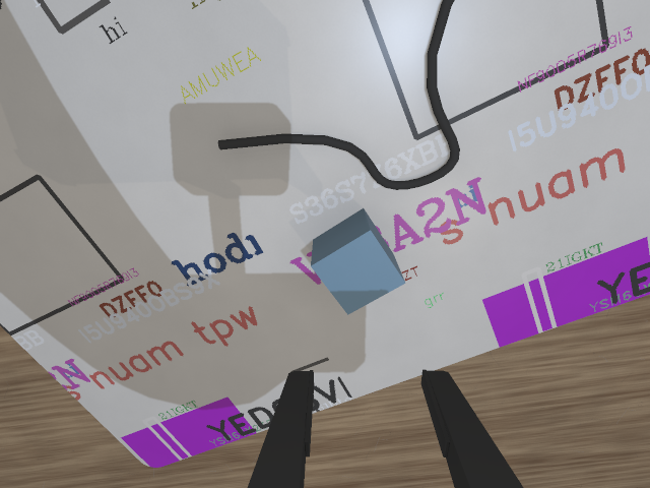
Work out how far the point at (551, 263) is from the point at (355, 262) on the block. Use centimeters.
Just about 12.7 cm.

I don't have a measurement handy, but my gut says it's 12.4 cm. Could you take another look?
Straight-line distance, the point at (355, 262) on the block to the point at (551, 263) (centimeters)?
Around 12.7 cm, point to point.

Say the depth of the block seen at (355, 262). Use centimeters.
It's roughly 17.2 cm from the lens.

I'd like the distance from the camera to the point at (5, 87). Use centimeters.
That's 17.3 cm.

